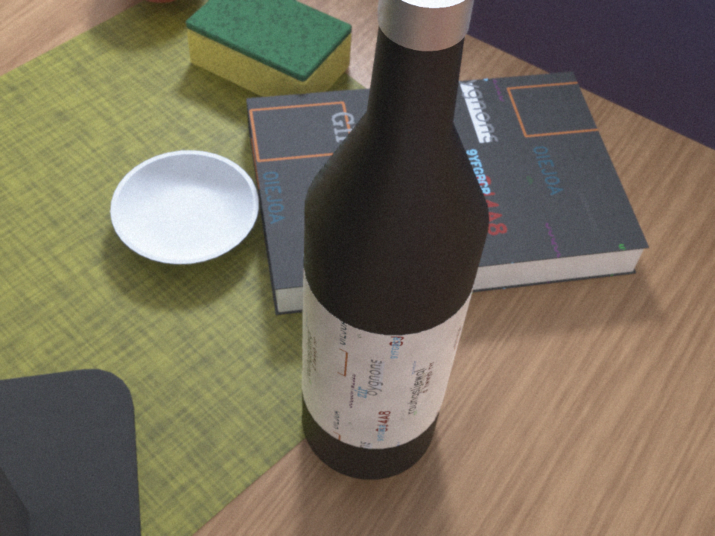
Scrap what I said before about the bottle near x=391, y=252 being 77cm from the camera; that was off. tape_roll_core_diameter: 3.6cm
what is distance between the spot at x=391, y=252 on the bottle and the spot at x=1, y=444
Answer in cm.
27.1
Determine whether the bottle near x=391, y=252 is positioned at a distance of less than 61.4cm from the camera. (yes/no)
Yes.
